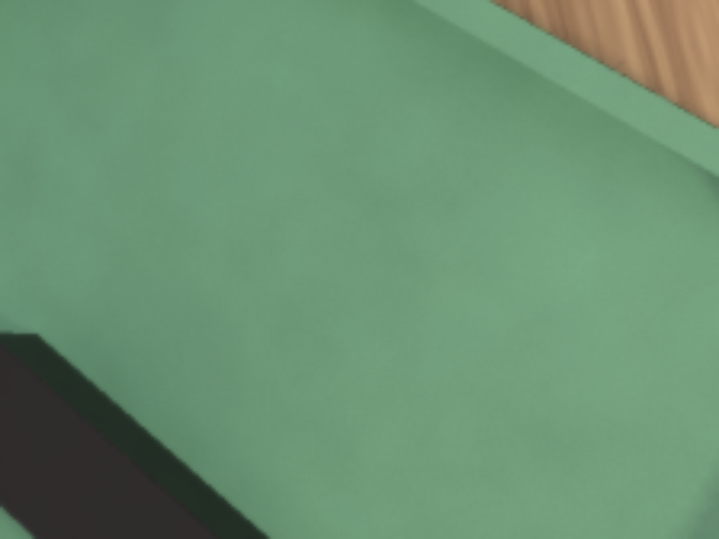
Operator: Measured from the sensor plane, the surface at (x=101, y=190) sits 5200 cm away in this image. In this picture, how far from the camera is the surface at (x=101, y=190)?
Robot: It looks closer to 41.5 cm, so I'd double-check that 5200 cm.
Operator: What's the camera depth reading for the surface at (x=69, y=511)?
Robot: approx. 39 cm
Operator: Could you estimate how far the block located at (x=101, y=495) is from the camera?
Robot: approx. 38.6 cm
